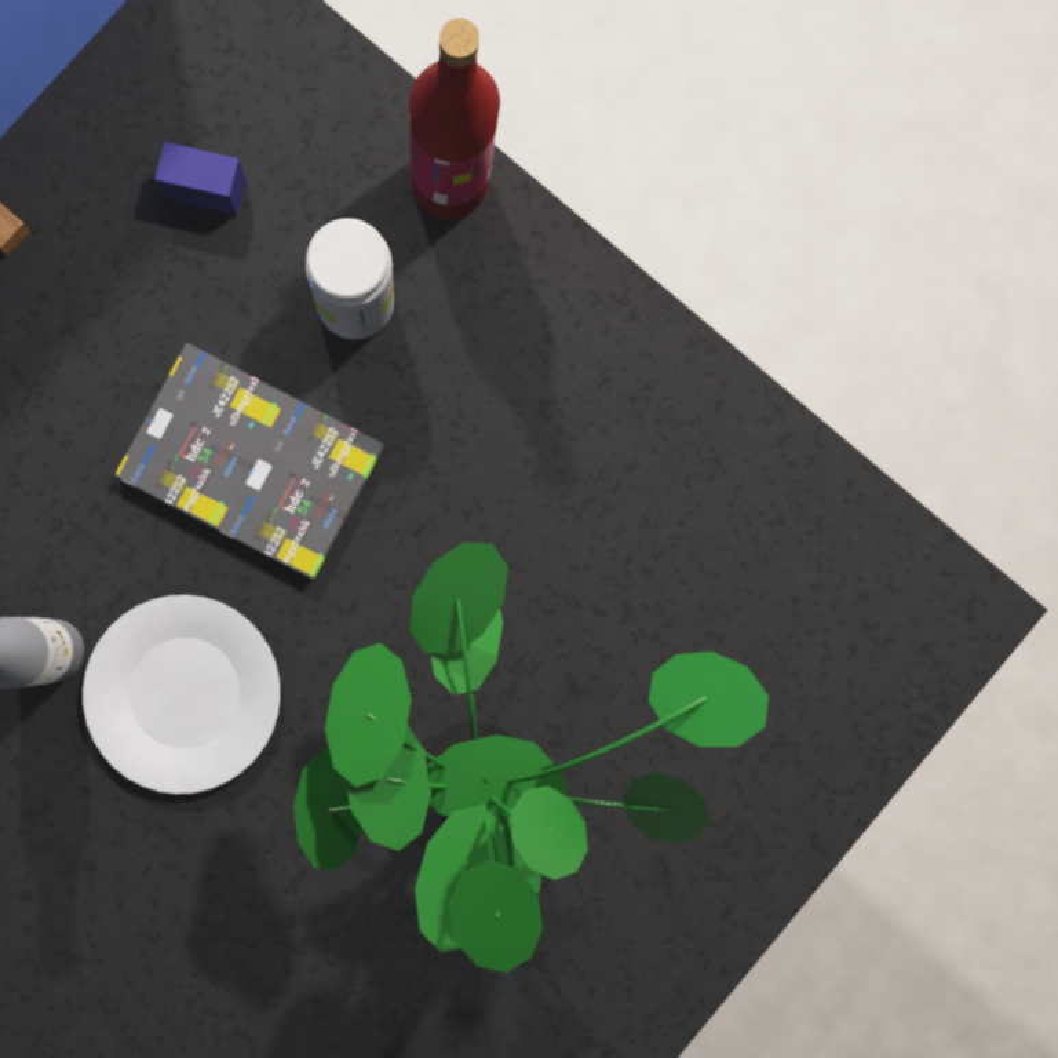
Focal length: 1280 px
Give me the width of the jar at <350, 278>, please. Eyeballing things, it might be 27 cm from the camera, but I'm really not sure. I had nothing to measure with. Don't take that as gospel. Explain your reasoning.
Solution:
Depth ≈ 108.7 cm
Edges: (308, 282), (392, 276)
Size in the image = √((392 - 308)² + (282 - 276)²) = 84 px
Physical size = depth · size in the image / focal length = 108.7 · 84 / 1280 = 7.1 cm
